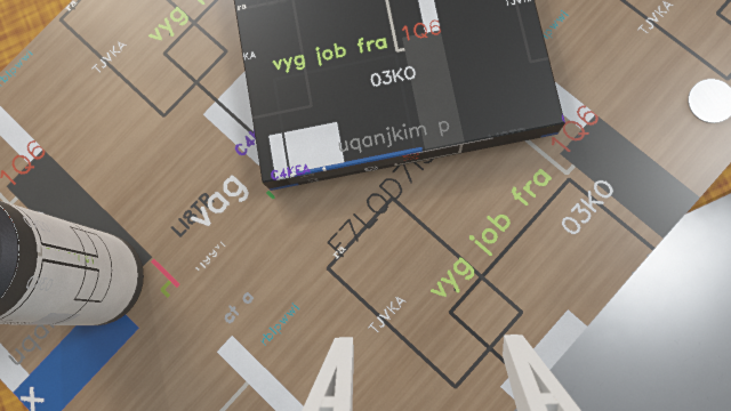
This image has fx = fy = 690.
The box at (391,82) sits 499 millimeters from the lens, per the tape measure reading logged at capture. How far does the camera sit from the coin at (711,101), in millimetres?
505 mm.
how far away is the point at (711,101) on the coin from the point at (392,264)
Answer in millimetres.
264 mm.
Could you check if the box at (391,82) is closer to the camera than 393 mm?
No.
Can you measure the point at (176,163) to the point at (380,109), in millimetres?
167 mm.
